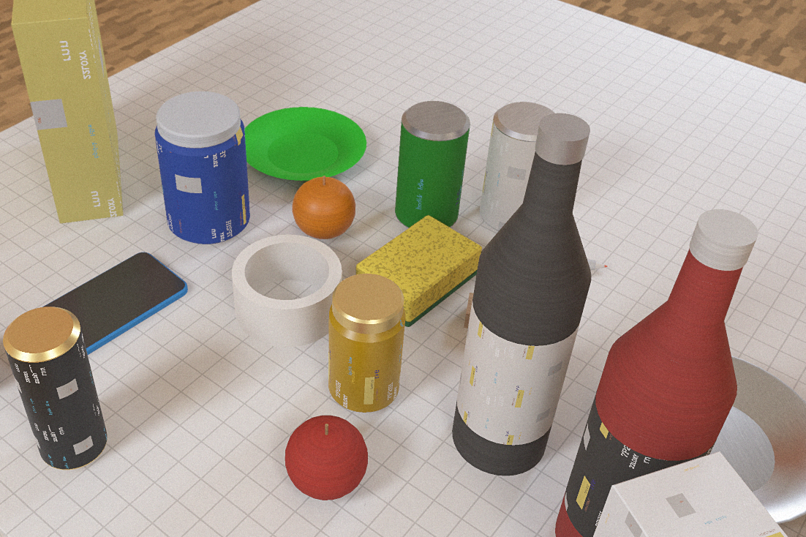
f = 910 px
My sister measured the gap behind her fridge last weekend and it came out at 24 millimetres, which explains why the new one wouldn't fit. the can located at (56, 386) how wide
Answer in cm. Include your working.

Depth ≈ 66.1 cm
Edge pixels: (22, 399), (92, 376)
Size in pixels = √((92 - 22)² + (399 - 376)²) = 74 px
Real size = depth · size in pixels / focal length = 66.1 · 74 / 910 = 5.4 cm
